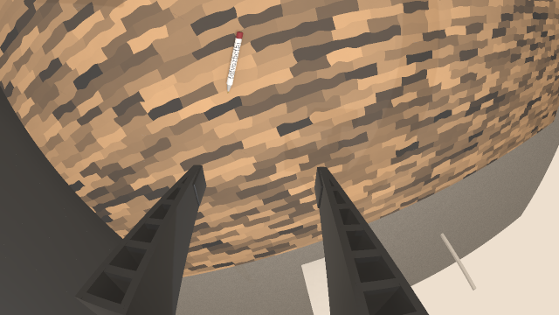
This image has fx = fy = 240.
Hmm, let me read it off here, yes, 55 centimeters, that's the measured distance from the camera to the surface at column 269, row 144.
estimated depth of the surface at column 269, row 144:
55 centimeters
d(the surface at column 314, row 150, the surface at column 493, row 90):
64.6 centimeters
